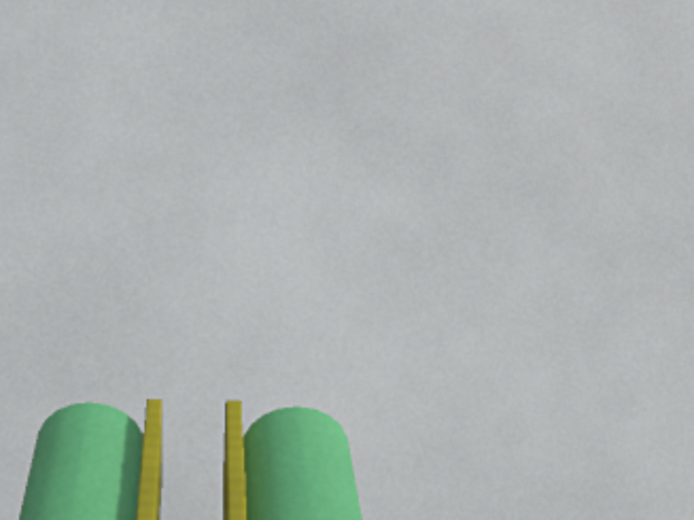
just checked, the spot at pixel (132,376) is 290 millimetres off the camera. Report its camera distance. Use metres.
0.29 meters.
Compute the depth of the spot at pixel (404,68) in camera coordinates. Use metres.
0.33 meters.
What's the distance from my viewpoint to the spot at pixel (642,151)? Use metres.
0.347 meters.
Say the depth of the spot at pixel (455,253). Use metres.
0.323 meters.
